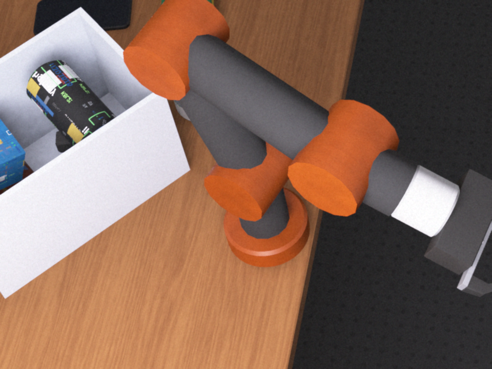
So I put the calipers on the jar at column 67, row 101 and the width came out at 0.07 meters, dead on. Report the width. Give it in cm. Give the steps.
Physical span = 7.0 cm, as given
Answer: 7.0 cm
